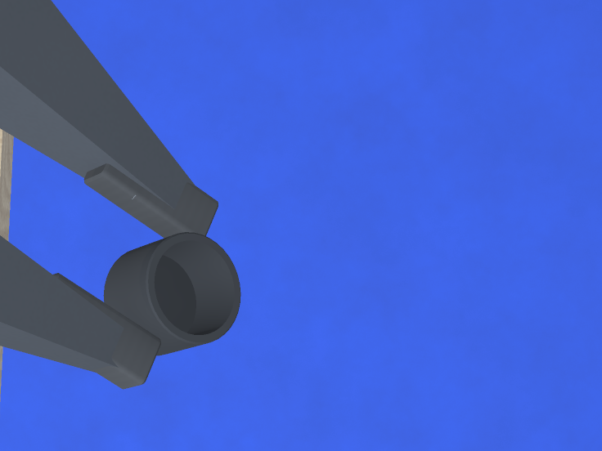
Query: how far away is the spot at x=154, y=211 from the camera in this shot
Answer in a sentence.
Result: The camera is separated from the spot at x=154, y=211 by 312 millimeters.
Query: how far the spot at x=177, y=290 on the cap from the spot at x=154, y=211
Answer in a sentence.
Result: In the real scene, the spot at x=177, y=290 on the cap and the spot at x=154, y=211 are separated by 18 millimeters, point to point.
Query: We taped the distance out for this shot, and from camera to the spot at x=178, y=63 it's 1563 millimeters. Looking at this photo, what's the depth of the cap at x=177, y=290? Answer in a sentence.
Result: The distance from the camera to the cap at x=177, y=290 is 322 millimeters.
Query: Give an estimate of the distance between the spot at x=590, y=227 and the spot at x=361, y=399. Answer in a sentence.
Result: As the crow flies, the spot at x=590, y=227 to the spot at x=361, y=399 is 253 millimeters.
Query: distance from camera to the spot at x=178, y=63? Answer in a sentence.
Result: The range from the camera to the spot at x=178, y=63 is 1563 millimeters.
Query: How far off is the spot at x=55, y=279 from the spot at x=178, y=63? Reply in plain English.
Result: Straight-line distance, the spot at x=178, y=63 to the spot at x=55, y=279: 1280 millimeters.
